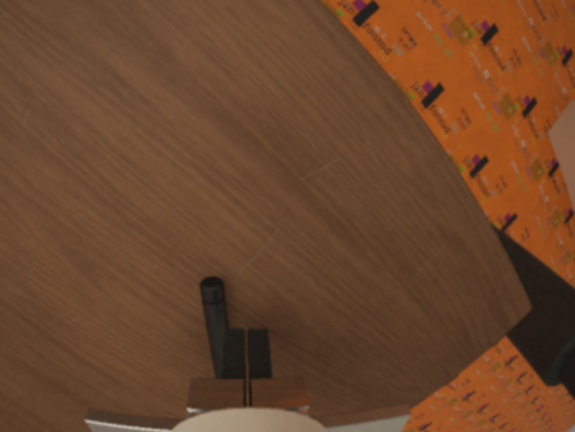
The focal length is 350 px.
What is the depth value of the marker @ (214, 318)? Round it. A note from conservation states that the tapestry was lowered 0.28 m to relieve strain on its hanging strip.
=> approximately 0.16 m
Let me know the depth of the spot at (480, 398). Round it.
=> approximately 1.52 m
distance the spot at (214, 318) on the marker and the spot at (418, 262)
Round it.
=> approximately 0.11 m
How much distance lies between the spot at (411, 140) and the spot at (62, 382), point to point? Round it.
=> approximately 0.26 m
